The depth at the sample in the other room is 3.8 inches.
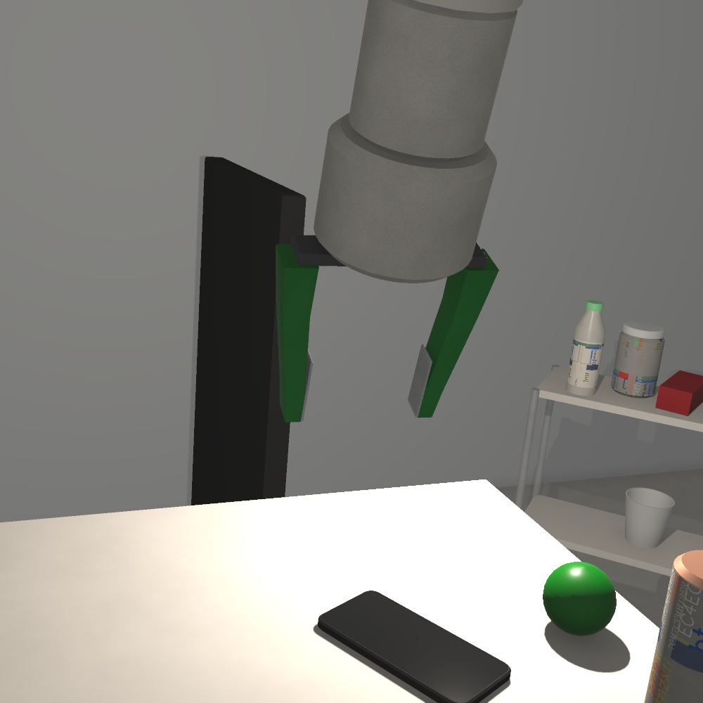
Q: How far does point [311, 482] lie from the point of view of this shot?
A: Roughly 117.1 inches from the viewpoint.
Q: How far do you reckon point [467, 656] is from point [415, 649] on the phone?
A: The distance is about 1.5 inches.
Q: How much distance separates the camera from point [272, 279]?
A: About 74.9 inches.
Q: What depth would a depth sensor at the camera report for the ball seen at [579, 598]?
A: Approximately 27.5 inches.
